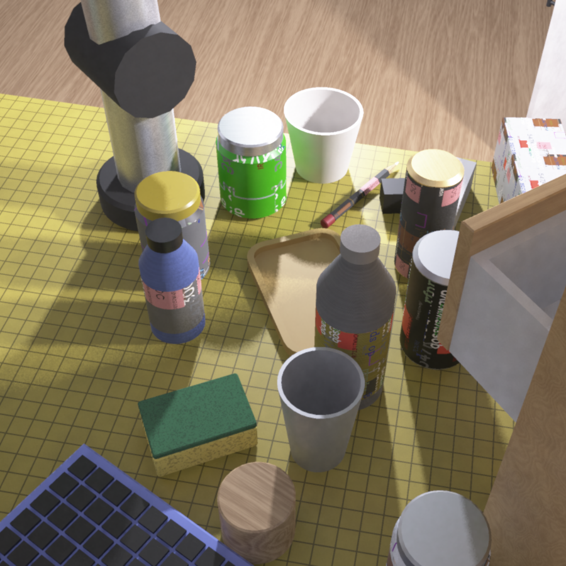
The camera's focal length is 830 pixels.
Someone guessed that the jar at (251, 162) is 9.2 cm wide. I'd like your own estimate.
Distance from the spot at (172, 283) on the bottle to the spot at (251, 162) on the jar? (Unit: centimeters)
17.6 cm.
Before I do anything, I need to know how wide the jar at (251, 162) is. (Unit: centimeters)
6.9 cm.
